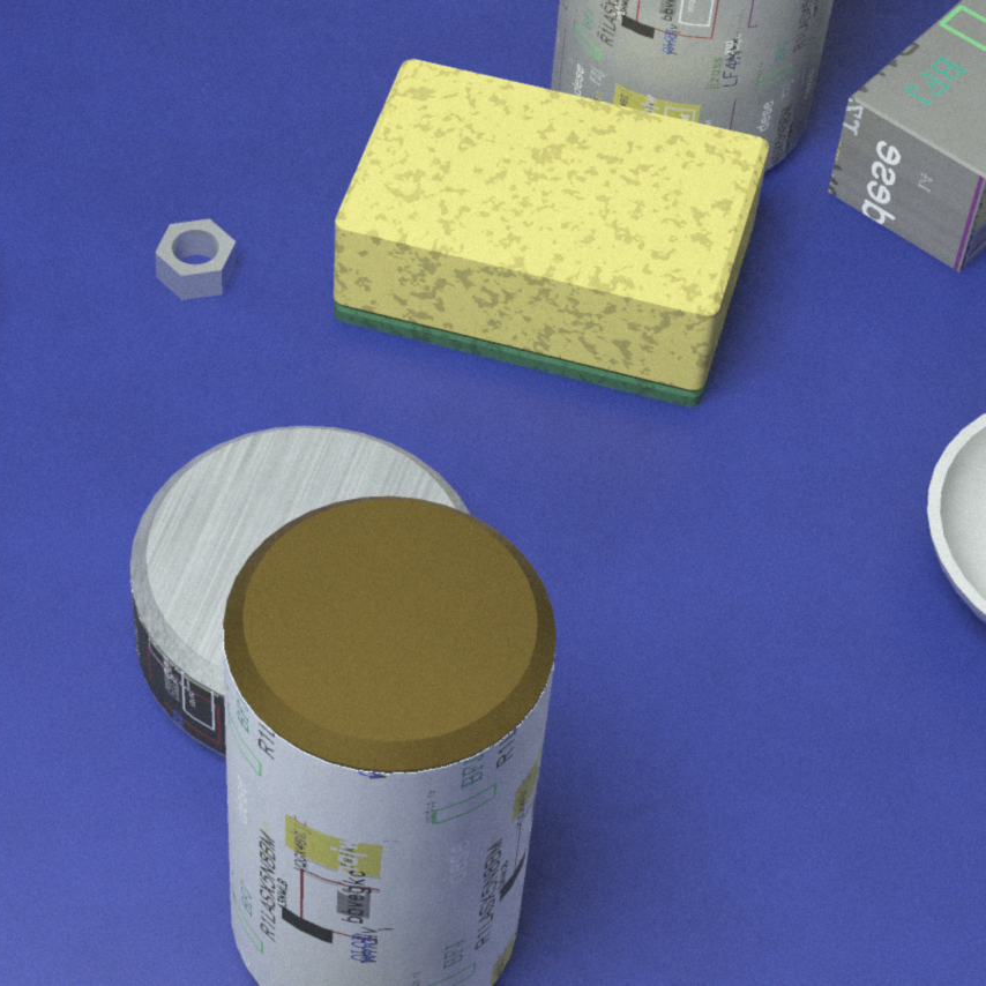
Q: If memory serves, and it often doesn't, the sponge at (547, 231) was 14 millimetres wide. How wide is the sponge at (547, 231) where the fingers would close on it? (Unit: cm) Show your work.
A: Depth ~ 72.4 cm
Edges: (352, 181), (739, 275)
Size in pixels = sqrt((739 - 352)**2 + (275 - 181)**2) = 398 px
Focal length ~ 2780 px
Physical size = depth * size in pixels / focal length = 72.4 * 398 / 2780 = 10.4 cm
